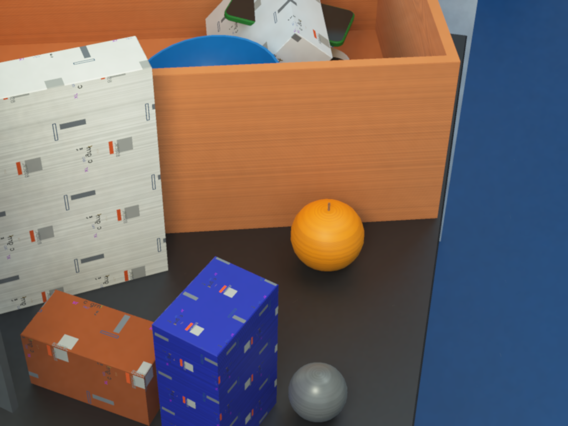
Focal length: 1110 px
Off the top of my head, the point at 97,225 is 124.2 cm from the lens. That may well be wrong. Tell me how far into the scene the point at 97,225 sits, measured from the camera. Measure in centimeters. ~114.1 cm
